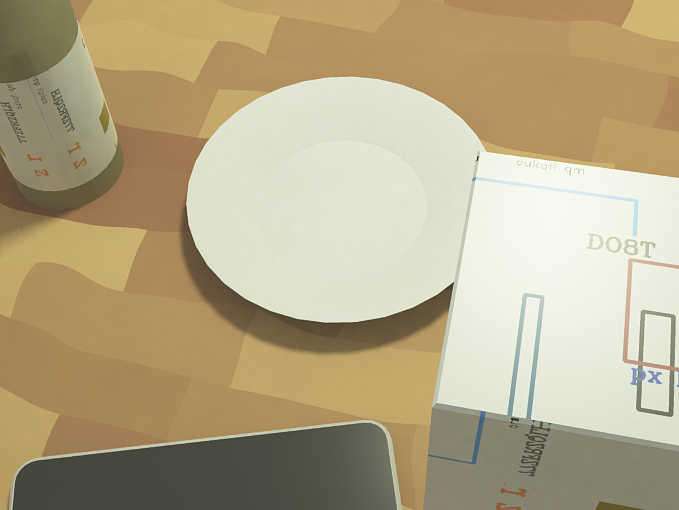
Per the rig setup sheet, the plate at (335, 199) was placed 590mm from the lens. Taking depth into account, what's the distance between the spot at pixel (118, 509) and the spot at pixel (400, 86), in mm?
312 millimeters
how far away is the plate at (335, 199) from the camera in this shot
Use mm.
590 millimeters
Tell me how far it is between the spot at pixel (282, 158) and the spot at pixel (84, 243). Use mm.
134 millimeters
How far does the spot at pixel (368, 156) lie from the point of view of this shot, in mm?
608 millimeters
